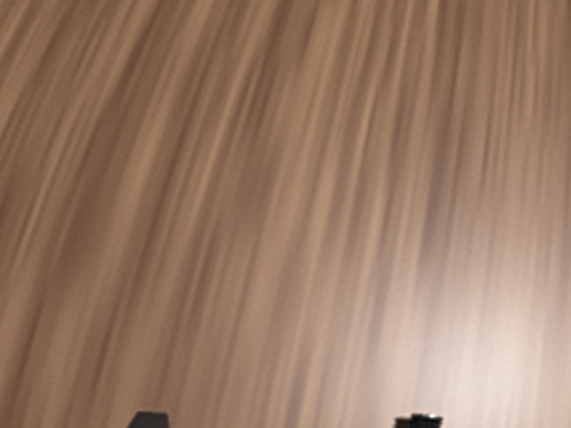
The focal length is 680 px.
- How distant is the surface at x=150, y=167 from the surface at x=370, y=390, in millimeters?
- 78 millimetres
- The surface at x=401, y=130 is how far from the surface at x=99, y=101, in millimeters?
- 83 millimetres
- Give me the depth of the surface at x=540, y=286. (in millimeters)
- 169 millimetres
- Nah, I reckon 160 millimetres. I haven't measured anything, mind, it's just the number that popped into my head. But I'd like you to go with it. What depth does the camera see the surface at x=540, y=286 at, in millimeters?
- 169 millimetres
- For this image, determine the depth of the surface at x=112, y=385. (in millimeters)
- 152 millimetres
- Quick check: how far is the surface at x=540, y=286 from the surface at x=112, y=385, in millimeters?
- 111 millimetres
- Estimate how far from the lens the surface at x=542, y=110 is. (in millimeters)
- 189 millimetres
